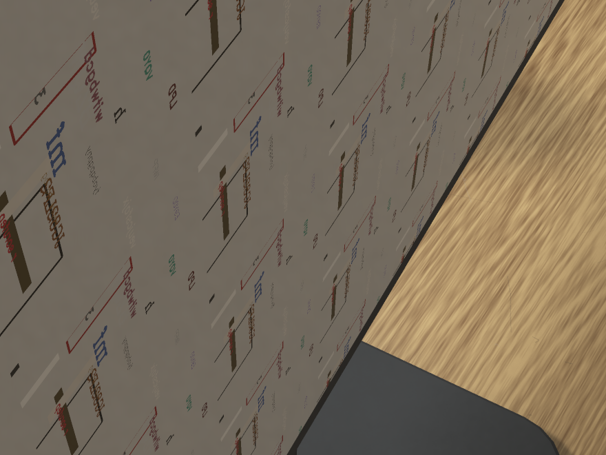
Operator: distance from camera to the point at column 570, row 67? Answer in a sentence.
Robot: The z-distance from the camera to the point at column 570, row 67 is 26 inches.
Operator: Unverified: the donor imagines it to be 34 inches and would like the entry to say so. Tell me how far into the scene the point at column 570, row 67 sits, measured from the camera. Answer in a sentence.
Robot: Seen from the camera, the point at column 570, row 67 lies at a depth of 26 inches.
